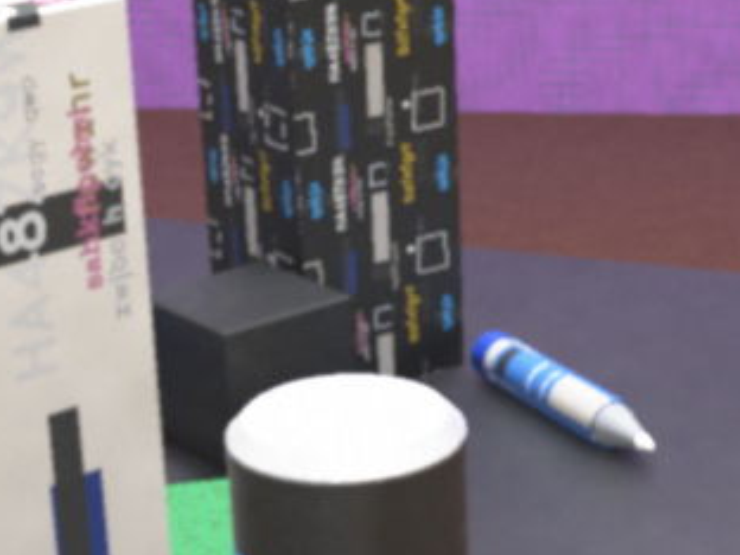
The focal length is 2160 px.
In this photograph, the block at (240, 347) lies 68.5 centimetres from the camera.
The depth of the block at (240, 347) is 68.5 centimetres.
